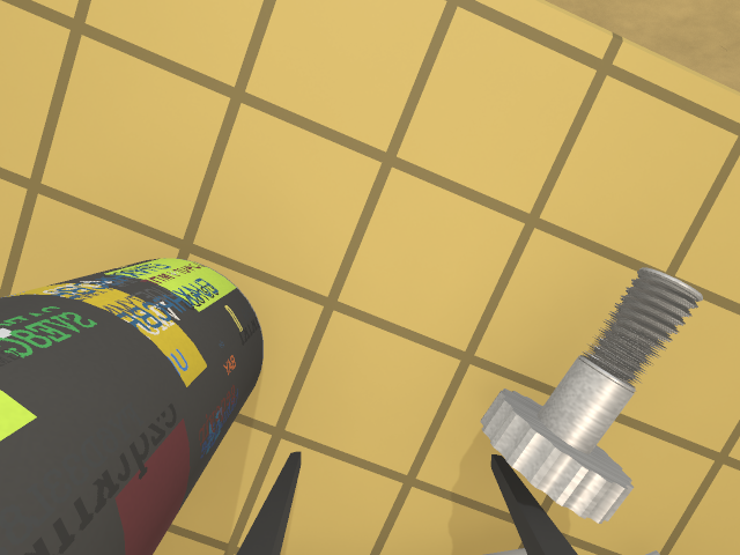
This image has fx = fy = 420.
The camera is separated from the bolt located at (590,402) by 10.8 cm.
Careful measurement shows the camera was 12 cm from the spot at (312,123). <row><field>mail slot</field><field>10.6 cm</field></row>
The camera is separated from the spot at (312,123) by 12 cm.
